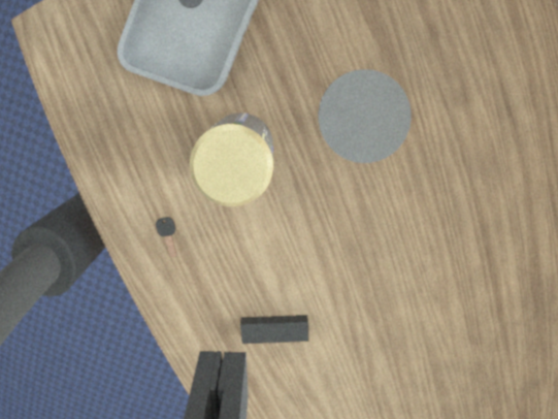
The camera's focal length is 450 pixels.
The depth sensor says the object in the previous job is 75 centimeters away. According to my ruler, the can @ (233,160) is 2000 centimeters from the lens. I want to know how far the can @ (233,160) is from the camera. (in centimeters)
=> 2000 centimeters can't be right. It looks like about 34.7 centimeters.
